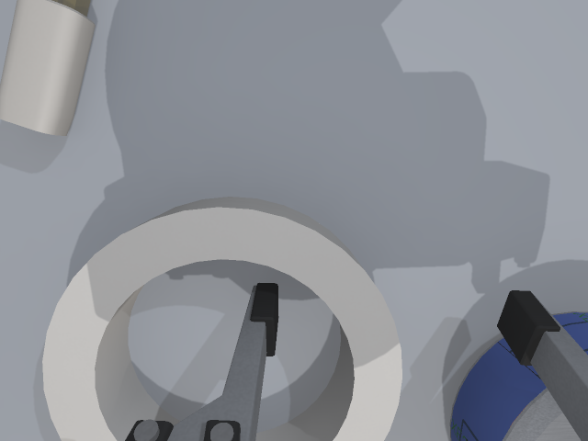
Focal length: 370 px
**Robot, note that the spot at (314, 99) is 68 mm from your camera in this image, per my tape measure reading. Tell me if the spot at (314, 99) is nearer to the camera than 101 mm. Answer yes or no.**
yes

